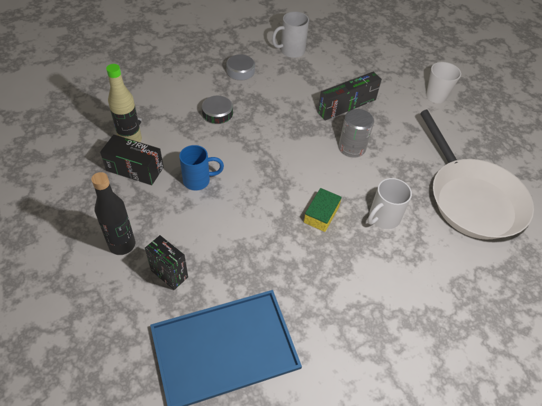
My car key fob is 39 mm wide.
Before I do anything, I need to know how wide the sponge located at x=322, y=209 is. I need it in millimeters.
61 mm
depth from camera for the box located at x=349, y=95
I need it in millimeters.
1405 mm
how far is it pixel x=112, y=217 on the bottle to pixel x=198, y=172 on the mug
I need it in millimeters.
253 mm
